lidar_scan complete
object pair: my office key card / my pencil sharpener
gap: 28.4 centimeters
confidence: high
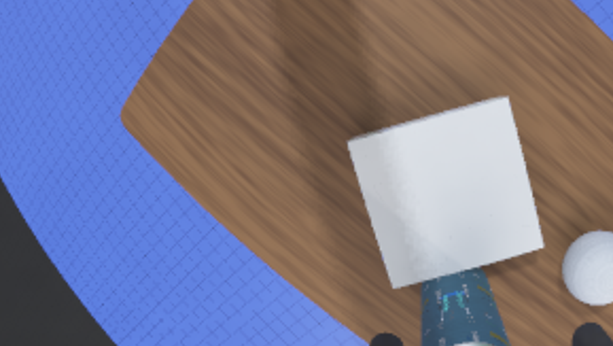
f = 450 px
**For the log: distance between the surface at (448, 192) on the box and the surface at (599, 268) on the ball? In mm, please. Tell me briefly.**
About 119 mm apart.

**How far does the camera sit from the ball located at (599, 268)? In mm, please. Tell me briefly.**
That's 254 mm.

